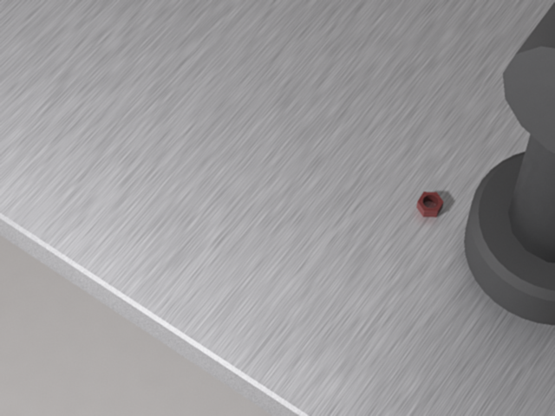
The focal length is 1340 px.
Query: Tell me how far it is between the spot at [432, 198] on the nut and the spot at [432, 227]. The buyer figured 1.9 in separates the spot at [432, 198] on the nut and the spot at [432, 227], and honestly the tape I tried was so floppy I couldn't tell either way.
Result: 0.7 in
